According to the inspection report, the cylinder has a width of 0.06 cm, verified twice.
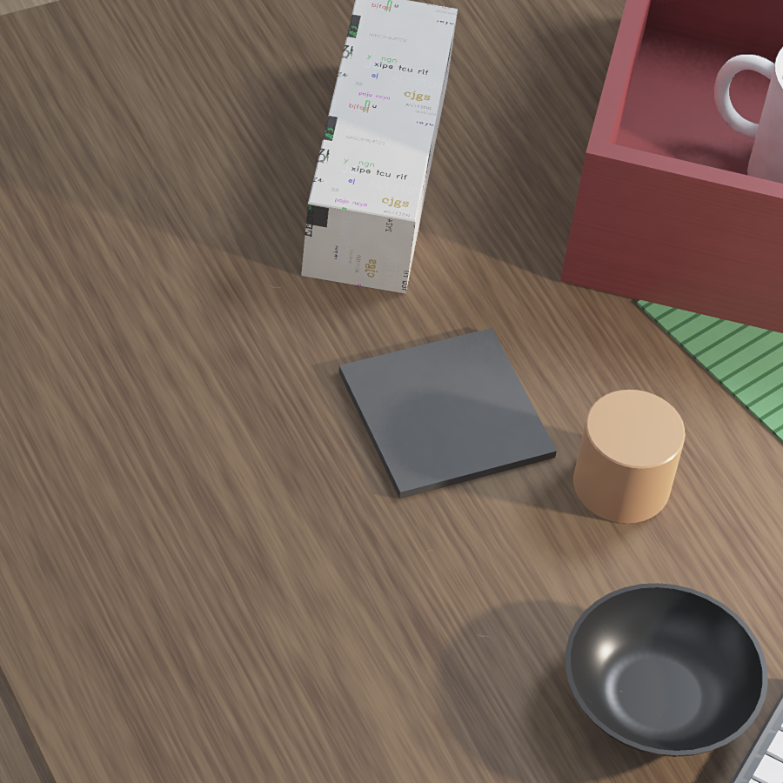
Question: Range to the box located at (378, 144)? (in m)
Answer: The camera is 1.8 metres from the box located at (378, 144).

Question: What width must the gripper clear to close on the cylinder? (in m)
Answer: 0.06 cm can't be right. It looks like about 0.06 metres.

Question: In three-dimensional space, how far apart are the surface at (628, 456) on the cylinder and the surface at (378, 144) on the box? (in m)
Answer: My estimate is 0.27 metres.

